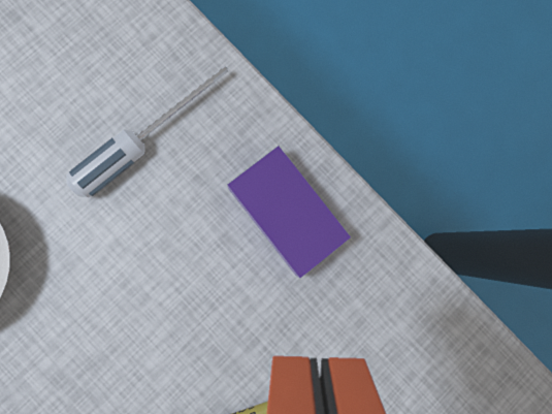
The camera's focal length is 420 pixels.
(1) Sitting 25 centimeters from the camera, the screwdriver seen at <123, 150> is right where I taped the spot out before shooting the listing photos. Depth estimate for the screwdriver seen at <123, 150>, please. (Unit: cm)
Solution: 25 centimeters
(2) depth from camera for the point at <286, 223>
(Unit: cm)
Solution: 25.2 centimeters
